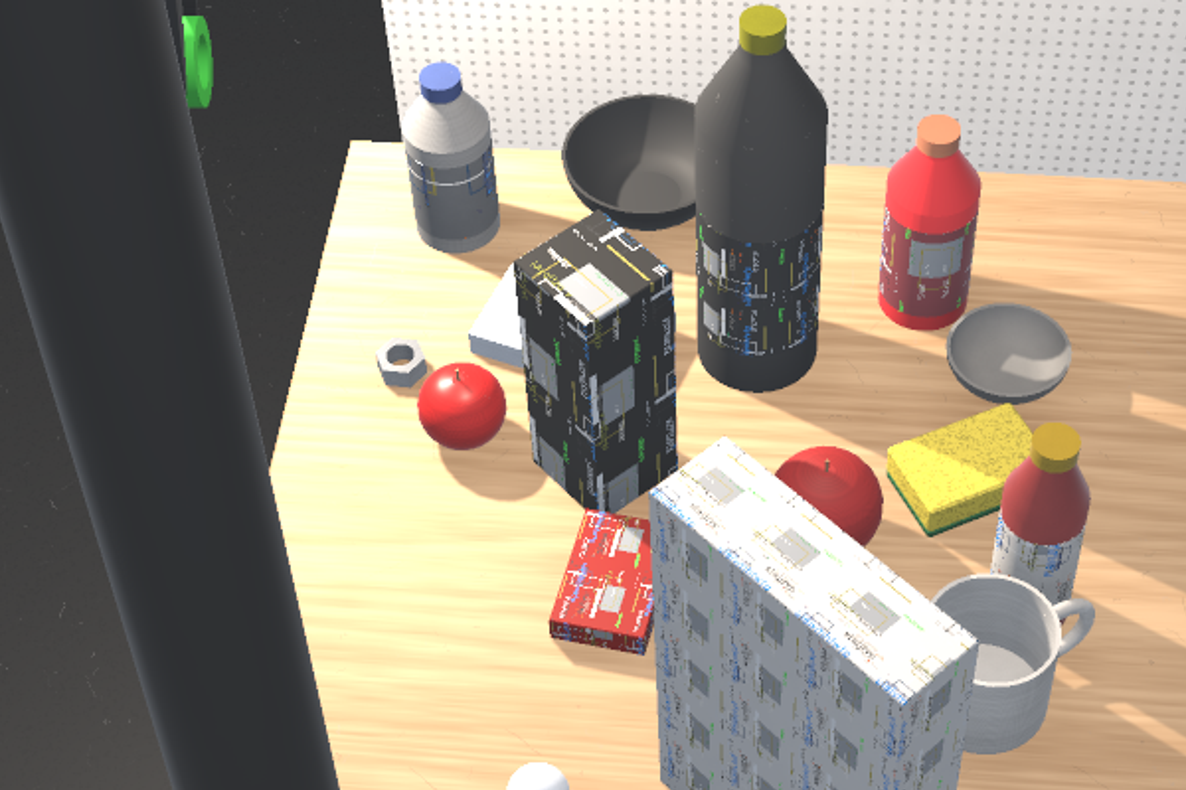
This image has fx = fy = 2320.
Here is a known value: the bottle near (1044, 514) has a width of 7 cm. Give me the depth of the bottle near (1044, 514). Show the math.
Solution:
Physical size = 7.0 cm (from the question)
Edge pixels: (1000, 503), (1085, 520)
Size in the image = √((1085 - 1000)² + (520 - 503)²) = 87 px
Distance = focal length × physical size / size in the image = 2320 × 7.0 / 87 = 186.7 cm
